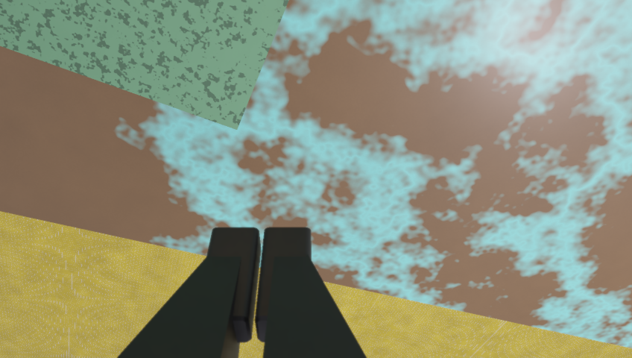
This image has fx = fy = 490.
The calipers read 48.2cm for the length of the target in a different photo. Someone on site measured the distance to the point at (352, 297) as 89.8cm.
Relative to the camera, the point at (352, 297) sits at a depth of 89.8cm.
